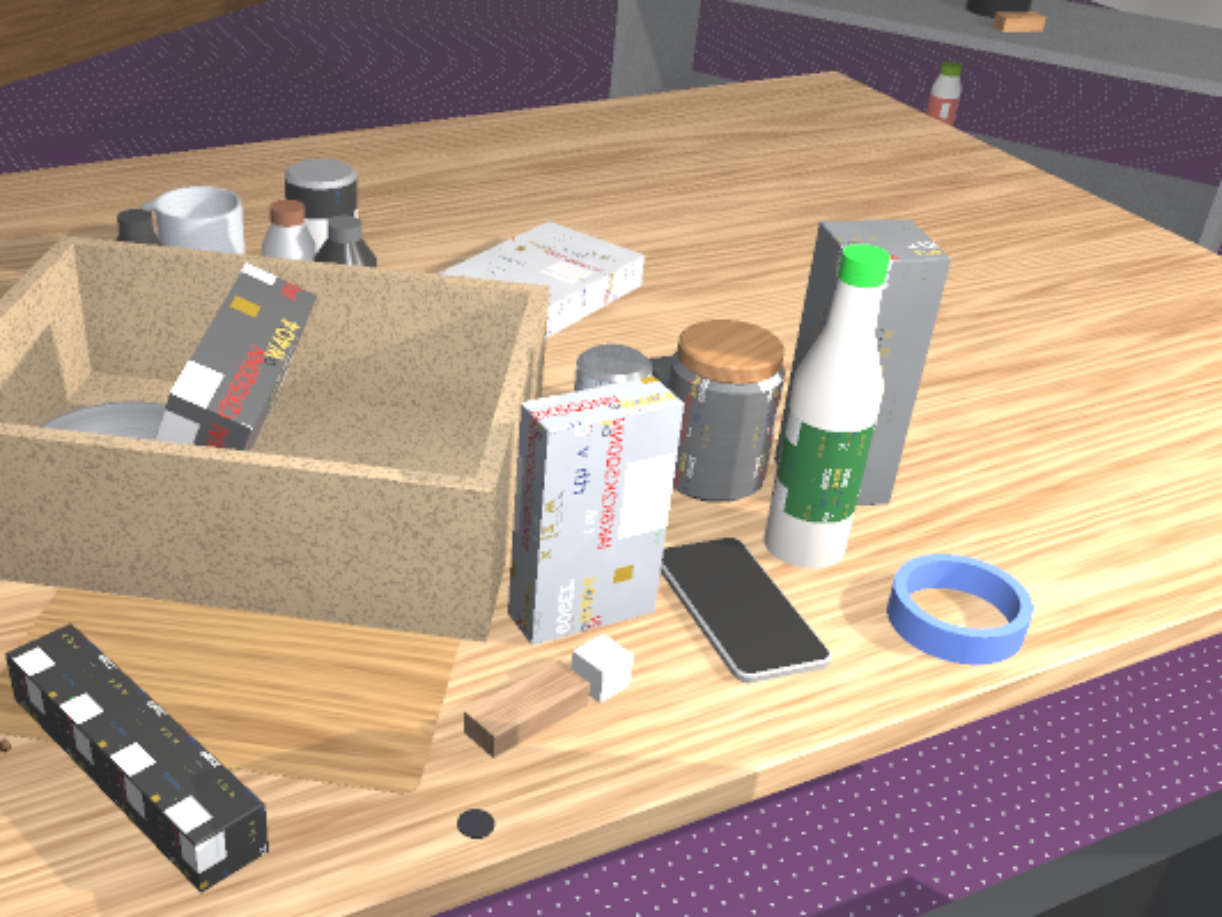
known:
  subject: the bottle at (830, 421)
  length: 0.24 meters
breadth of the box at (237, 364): 0.06 meters
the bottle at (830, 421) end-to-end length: 0.24 meters
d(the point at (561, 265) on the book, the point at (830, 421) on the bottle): 0.48 meters
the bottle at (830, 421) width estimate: 0.06 meters
